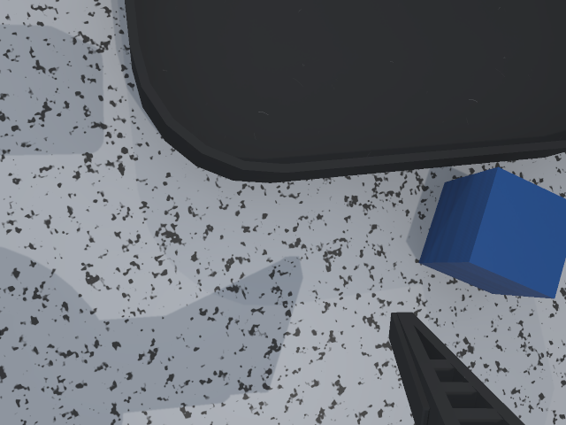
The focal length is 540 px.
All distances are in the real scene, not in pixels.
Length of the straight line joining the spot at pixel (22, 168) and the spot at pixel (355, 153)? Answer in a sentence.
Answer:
My estimate is 0.108 m.
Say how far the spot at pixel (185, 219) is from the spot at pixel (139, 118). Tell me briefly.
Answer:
approx 0.036 m
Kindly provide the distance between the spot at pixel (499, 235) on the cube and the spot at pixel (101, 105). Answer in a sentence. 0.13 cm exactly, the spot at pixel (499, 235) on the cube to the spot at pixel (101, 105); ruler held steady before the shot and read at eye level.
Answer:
0.13 cm can't be right. It looks like about 0.131 m.
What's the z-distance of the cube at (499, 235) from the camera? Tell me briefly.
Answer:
0.165 m.
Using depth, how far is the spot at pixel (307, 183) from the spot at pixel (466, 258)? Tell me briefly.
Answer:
Roughly 0.058 m in a straight line.
